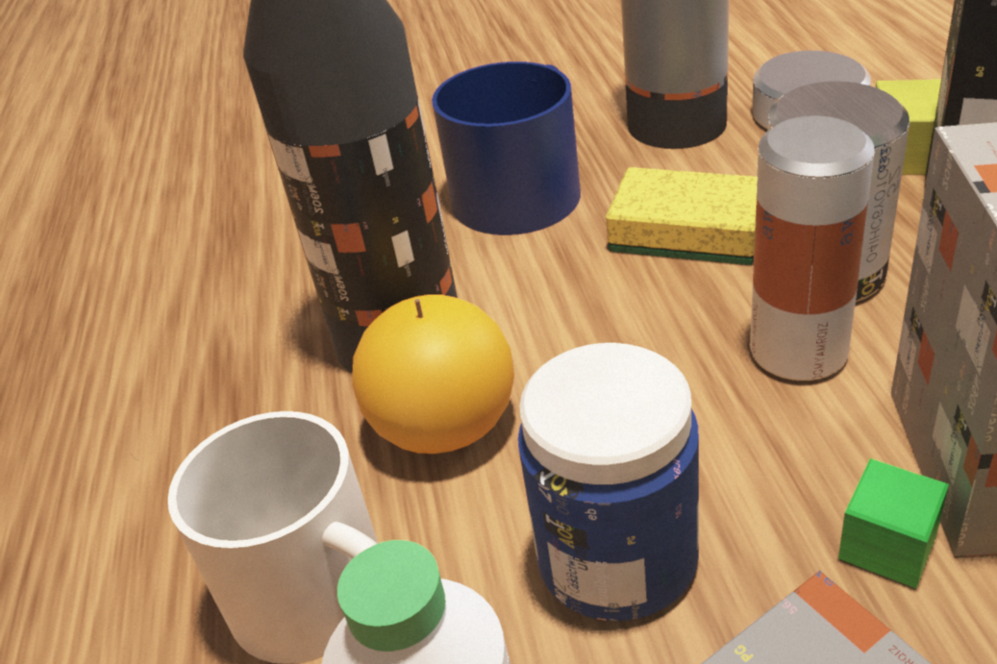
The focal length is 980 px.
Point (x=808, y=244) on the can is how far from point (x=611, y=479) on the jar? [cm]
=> 16.9 centimeters
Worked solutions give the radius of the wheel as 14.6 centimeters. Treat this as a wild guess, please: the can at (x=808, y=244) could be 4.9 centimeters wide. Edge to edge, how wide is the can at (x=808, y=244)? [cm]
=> 5.1 centimeters
